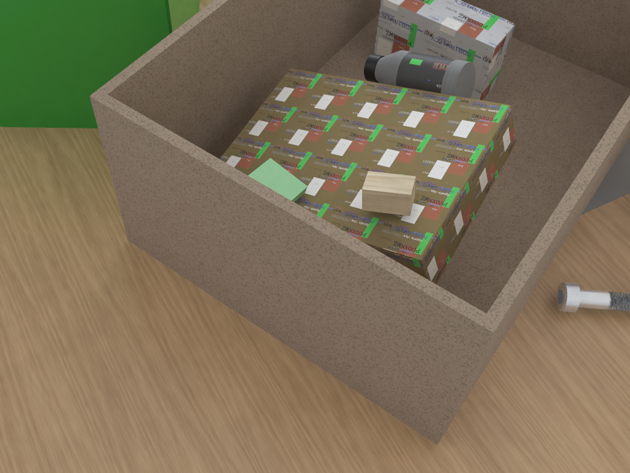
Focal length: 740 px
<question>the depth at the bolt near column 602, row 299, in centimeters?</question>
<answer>78.3 cm.</answer>
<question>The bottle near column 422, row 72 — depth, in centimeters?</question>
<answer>76.8 cm.</answer>
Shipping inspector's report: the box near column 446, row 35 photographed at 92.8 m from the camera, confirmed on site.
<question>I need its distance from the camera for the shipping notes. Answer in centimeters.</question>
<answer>92.8 m can't be right. It looks like about 92.8 cm.</answer>
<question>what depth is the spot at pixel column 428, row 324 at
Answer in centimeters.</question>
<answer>57.2 cm.</answer>
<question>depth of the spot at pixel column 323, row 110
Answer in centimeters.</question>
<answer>79.8 cm.</answer>
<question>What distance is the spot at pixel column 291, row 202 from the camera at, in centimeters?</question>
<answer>58.9 cm.</answer>
